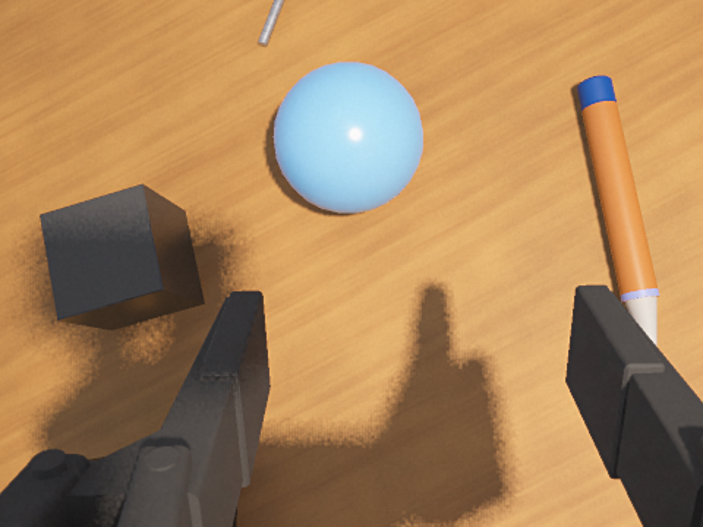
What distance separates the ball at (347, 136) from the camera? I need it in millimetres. 248 millimetres
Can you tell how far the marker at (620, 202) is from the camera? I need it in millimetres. 269 millimetres
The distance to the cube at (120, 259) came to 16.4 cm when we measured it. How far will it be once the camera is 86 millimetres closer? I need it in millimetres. 78 millimetres
